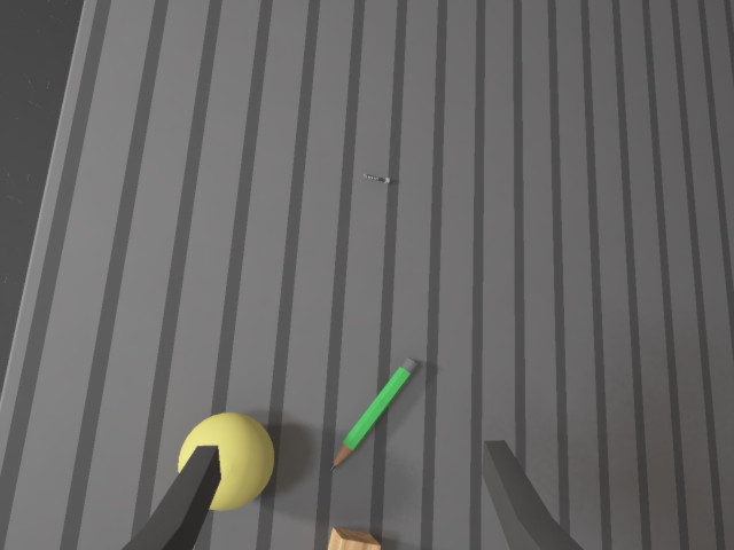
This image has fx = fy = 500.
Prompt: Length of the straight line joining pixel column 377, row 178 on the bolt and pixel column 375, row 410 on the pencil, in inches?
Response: 7.1

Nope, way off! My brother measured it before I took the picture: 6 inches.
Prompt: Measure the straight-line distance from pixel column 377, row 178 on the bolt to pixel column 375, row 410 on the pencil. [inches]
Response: 6

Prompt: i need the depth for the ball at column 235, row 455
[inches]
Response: 9.5

